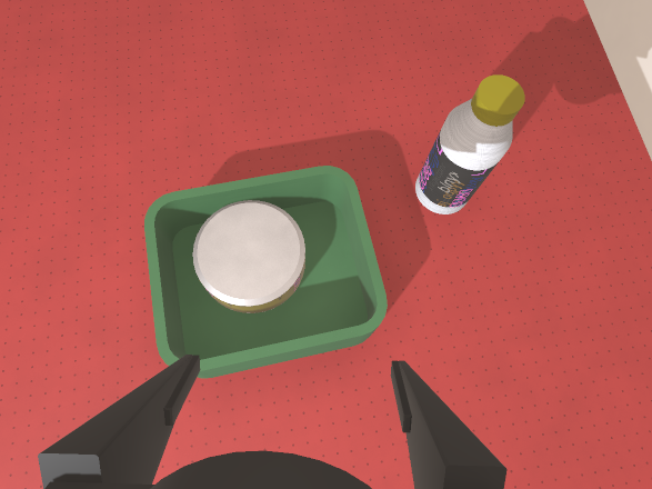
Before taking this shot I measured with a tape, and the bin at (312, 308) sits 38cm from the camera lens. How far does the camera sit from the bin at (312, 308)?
38cm.
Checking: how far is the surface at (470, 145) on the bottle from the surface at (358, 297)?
14.6cm.
